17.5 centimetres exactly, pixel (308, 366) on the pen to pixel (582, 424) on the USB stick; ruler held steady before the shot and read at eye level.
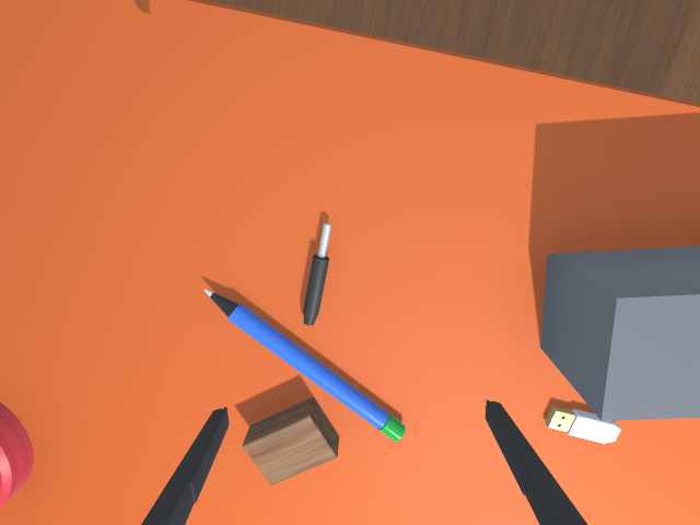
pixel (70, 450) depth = 28.8 centimetres
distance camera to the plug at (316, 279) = 23.4 centimetres
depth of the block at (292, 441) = 25.4 centimetres
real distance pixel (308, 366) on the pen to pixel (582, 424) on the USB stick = 17.5 centimetres
